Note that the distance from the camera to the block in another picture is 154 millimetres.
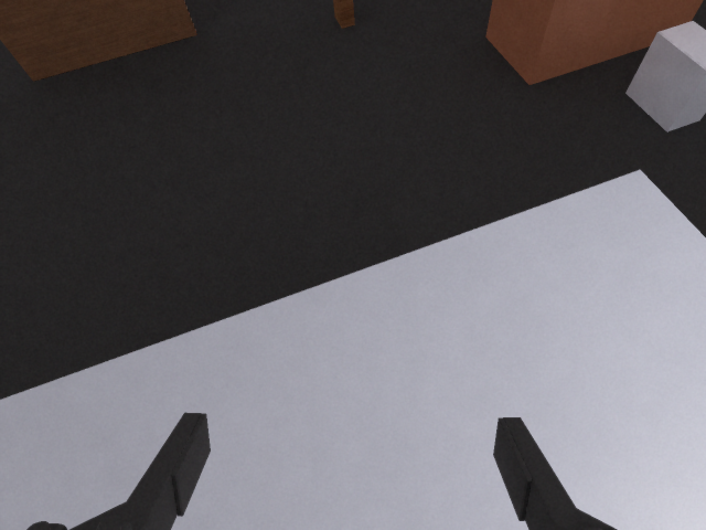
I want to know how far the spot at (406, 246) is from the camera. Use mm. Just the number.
1395
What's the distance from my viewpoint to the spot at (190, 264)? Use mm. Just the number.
1422
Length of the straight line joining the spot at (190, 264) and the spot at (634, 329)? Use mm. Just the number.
1268
